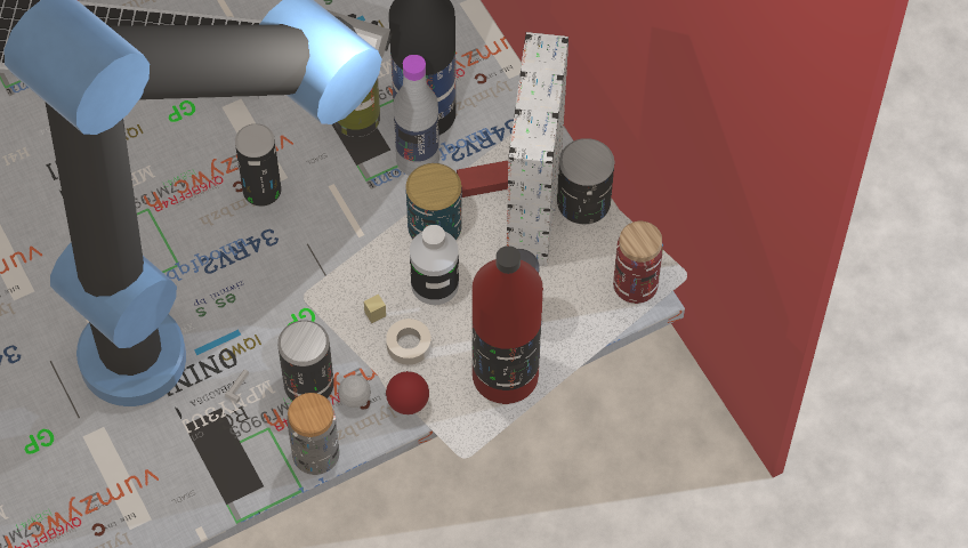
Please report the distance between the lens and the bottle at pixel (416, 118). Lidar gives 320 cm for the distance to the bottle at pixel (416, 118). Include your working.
Distance from the camera = 320.0 cm, as given
Answer: 320.0 cm
